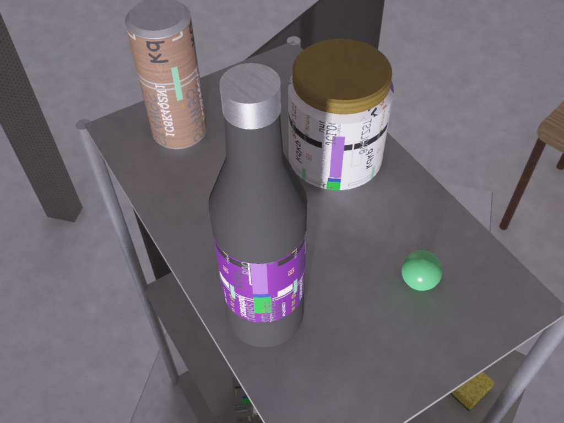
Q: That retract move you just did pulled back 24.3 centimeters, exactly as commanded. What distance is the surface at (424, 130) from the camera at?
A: 243.2 centimeters or so.
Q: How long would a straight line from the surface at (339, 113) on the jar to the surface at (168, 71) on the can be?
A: About 14.8 centimeters, straight-line.
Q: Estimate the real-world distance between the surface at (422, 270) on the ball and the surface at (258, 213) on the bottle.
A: Straight line: 17.9 centimeters.
